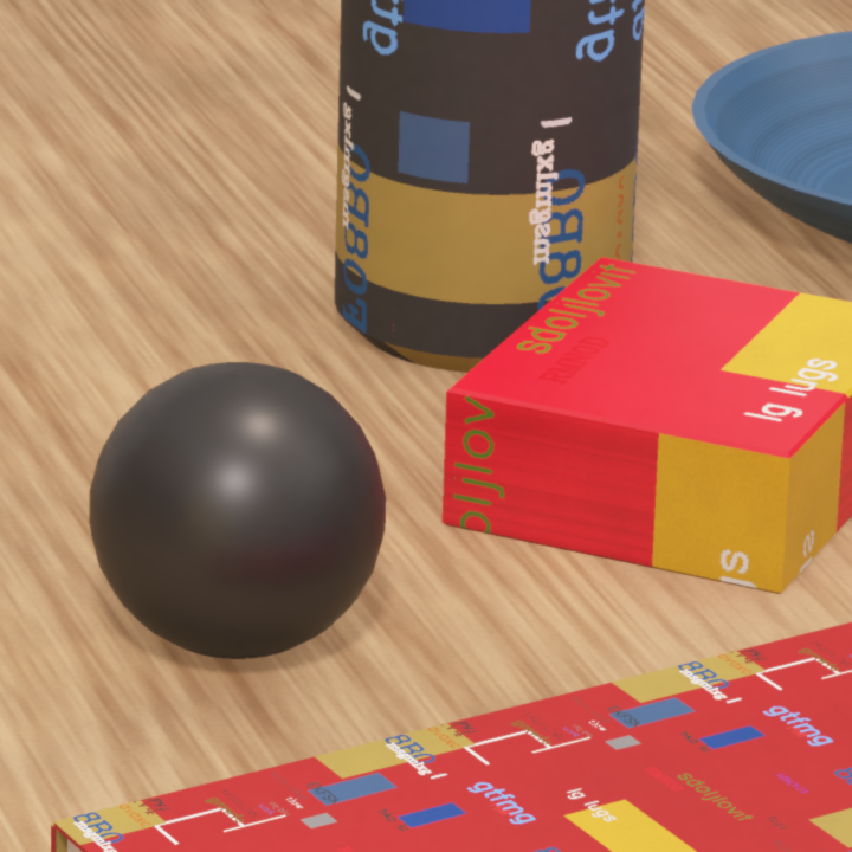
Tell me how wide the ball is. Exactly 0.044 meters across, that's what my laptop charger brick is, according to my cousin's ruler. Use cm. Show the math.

Depth ≈ 96.0 cm
Opposite edges: (90, 510), (385, 510)
Apparent size = 385 - 90 = 295 px
Focal length ≈ 5080 px
Actual size = depth * apparent size / focal length = 96.0 * 295 / 5080 = 5.6 cm
